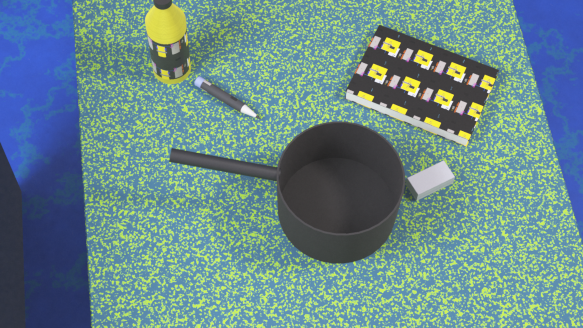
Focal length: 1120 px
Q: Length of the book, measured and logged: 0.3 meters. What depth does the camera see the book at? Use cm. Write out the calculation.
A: Actual span ≈ 30.0 cm, as given
Endpoints: (361, 60), (482, 108)
Span in pixels = √((482 - 361)² + (108 - 60)²) = 130 px
Depth = focal length × actual span / span in pixels = 1120 × 30.0 / 130 = 258.5 cm
